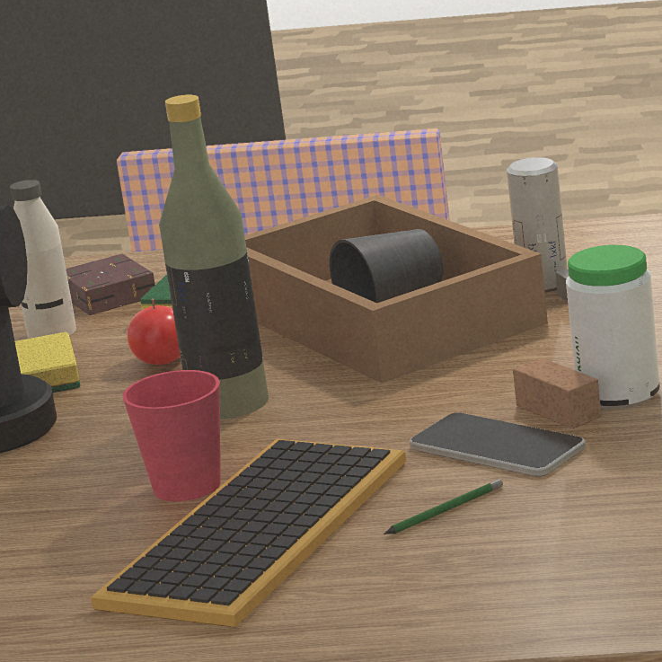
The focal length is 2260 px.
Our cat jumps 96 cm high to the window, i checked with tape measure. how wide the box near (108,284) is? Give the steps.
Depth: about 243.6 cm
Edge pixels: (70, 294), (151, 272)
Size in pixels = sqrt((151 - 70)^2 + (294 - 272)^2) = 84 px
Actual size = depth * size in pixels / focal length = 243.6 * 84 / 2260 = 9.1 cm
